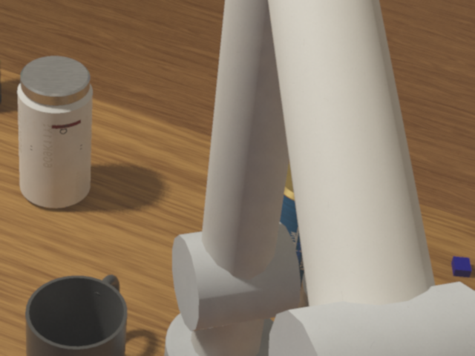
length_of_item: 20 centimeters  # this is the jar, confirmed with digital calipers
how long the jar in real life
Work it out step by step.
Real span = 20.0 cm (your figure)
No estimate is needed, so the answer is 20.0 cm.
